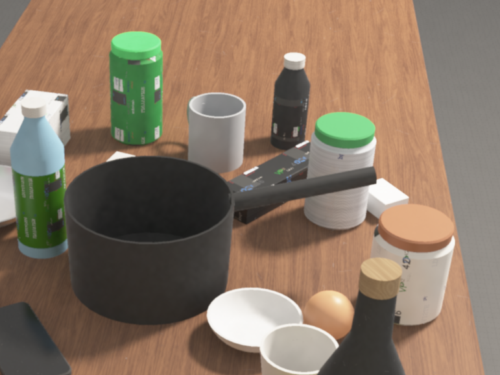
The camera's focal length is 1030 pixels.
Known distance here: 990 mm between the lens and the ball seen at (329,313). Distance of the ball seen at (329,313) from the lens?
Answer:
990 mm
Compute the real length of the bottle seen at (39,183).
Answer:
181 mm
